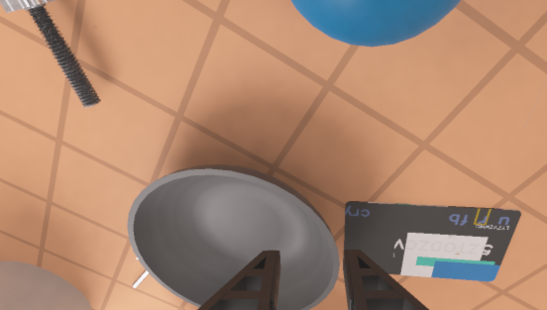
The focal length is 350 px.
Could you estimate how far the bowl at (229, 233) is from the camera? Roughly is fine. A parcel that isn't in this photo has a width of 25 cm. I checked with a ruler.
20 cm
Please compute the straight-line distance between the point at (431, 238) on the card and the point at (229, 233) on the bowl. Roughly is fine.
11 cm
